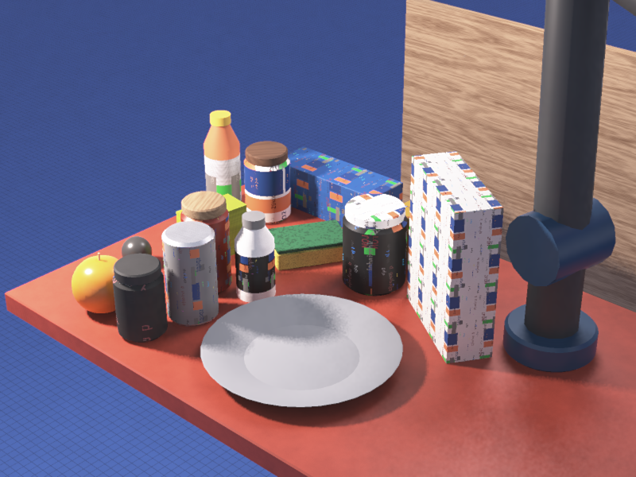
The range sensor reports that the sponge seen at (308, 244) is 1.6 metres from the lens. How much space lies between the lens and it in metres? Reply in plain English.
Depth: 1.6 metres.
